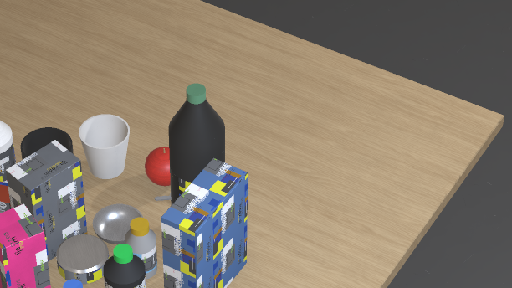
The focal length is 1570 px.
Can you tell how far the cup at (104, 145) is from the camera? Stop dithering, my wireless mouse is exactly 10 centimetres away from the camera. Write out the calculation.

True span: about 11.1 cm
Edges: (104, 114), (104, 178)
Span in the image = 178 - 114 = 64 px
Distance = focal length * true span / span in the image = 1570 * 11.1 / 64 = 272.3 cm
